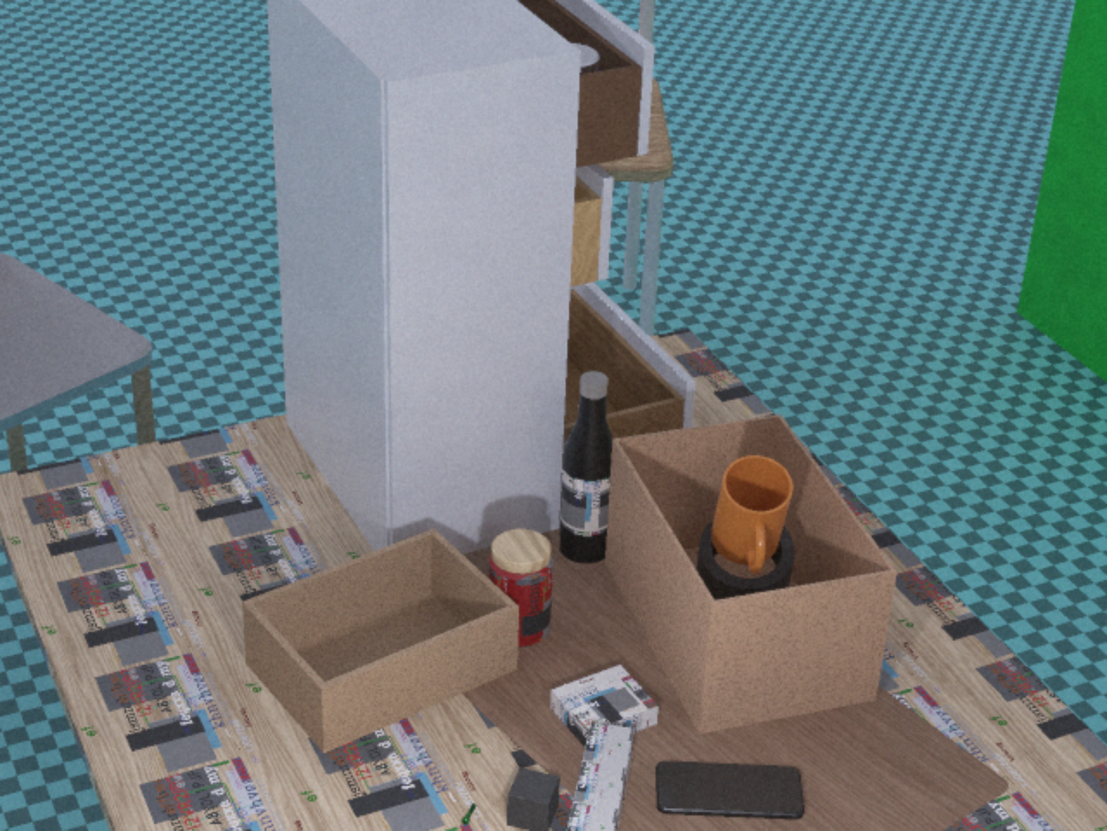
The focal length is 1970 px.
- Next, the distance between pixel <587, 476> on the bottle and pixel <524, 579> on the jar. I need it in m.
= 0.17
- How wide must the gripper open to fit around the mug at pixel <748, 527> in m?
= 0.07
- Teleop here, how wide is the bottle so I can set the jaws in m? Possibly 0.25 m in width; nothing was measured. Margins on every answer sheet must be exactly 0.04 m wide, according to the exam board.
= 0.05
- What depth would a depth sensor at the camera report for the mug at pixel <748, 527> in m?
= 2.05
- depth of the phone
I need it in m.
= 1.94
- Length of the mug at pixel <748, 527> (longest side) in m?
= 0.12
